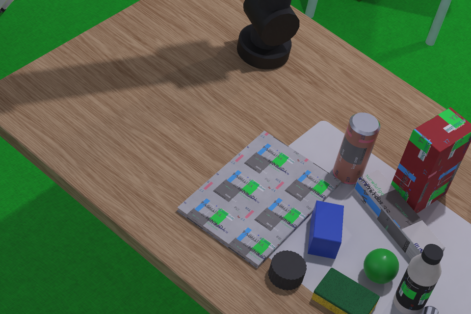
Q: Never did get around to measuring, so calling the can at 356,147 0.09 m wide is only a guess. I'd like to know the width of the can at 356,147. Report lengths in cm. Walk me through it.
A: Depth ≈ 170.1 cm
Edge pixels: (341, 143), (370, 153)
Apparent size = √((370 - 341)² + (153 - 143)²) = 31 px
Focal length ≈ 1010 px
Actual size = depth × apparent size / focal length = 170.1 × 31 / 1010 = 5.2 cm
